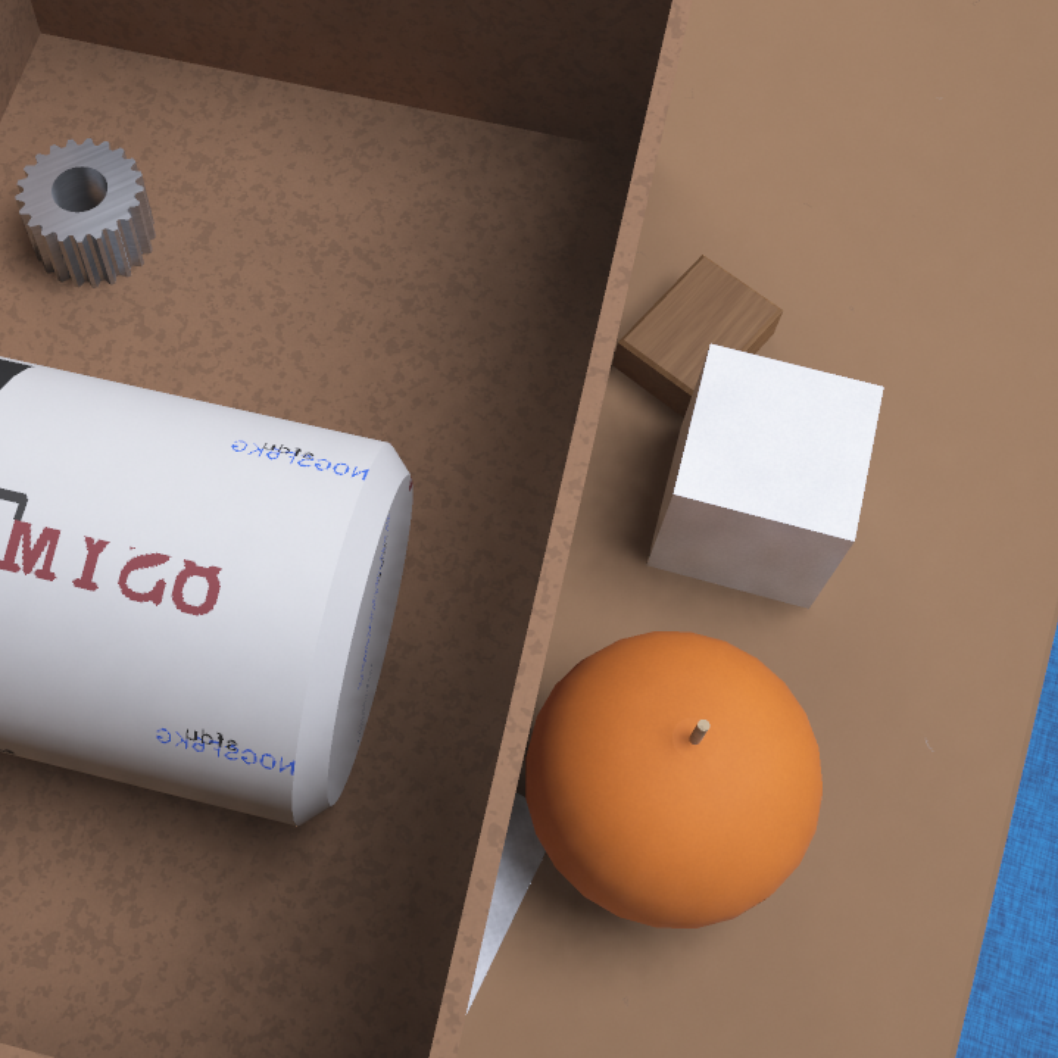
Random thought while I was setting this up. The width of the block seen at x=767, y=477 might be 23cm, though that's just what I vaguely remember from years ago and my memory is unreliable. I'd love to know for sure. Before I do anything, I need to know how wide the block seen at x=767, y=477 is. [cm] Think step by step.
Distance ~ 36.3 cm
Opposite edges: (674, 454), (861, 501)
Apparent size = sqrt((861 - 674)**2 + (501 - 454)**2) = 193 px
Focal length ~ 1490 px
Physical size = distance * apparent size / focal length = 36.3 * 193 / 1490 = 4.7 cm
